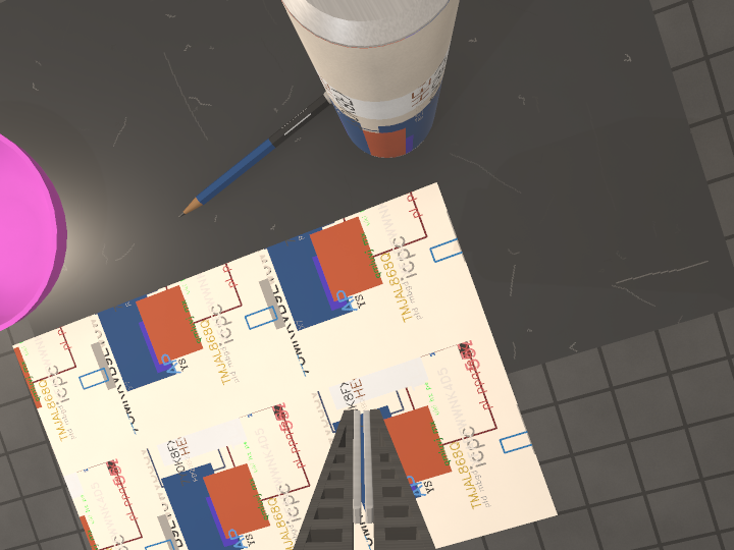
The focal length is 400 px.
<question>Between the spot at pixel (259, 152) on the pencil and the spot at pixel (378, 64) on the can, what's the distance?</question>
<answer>0.137 m</answer>
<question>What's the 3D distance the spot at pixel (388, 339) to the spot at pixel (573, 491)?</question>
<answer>0.141 m</answer>
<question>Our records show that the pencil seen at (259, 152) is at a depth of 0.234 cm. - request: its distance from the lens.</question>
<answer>I think there's been a mix-up: it looks like 0.234 m, not 0.234 cm.</answer>
